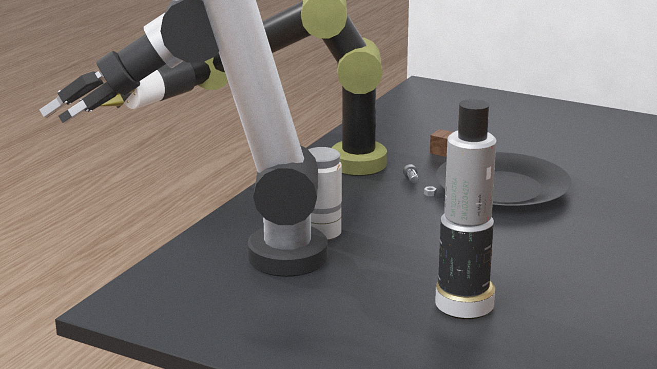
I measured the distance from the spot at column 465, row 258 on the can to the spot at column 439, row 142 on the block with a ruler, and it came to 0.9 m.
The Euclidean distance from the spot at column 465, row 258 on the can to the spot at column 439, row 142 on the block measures 0.9 m.
